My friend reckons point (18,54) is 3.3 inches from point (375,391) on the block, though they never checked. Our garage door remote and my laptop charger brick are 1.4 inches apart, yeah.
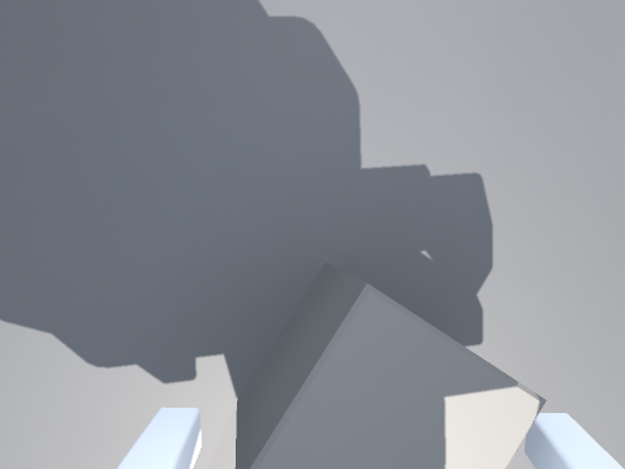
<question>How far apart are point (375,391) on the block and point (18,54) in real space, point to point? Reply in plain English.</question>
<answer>Roughly 4.4 inches.</answer>
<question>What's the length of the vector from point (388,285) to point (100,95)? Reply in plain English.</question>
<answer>3.5 inches or so.</answer>
